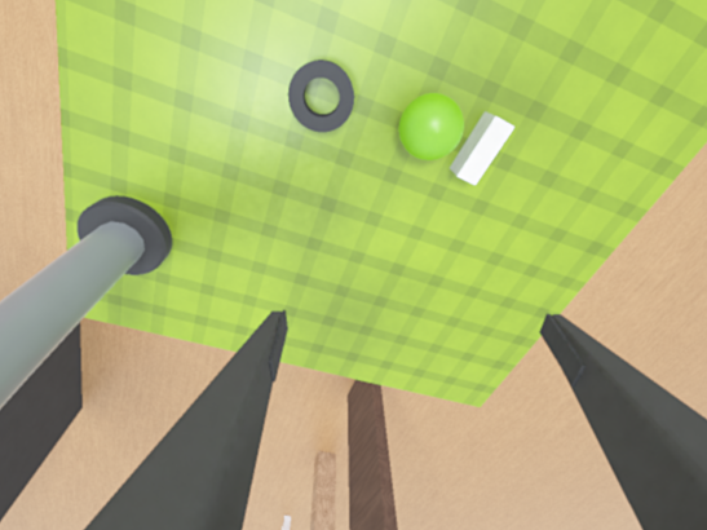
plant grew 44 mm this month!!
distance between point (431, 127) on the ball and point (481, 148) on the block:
66 mm
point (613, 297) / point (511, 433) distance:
1098 mm
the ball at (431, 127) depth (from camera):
281 mm
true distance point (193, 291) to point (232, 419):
394 mm
